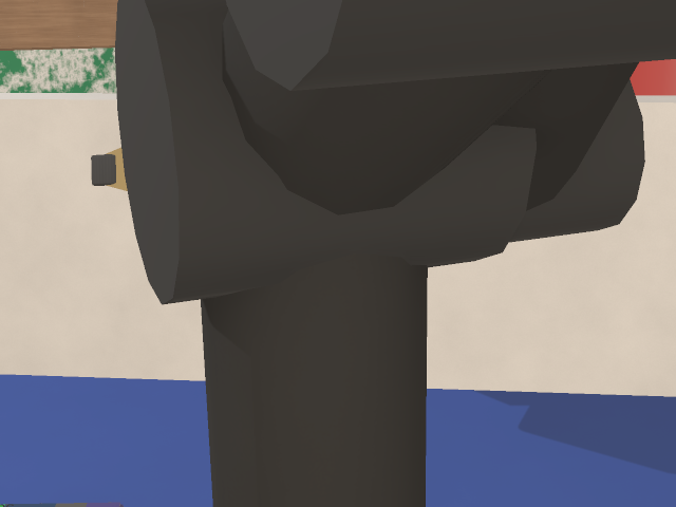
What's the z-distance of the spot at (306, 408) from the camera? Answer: about 0.269 meters
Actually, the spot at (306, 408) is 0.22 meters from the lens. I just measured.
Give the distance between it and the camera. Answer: 0.22 meters
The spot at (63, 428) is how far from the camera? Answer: about 0.441 meters
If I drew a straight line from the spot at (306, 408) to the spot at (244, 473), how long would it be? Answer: about 0.023 meters
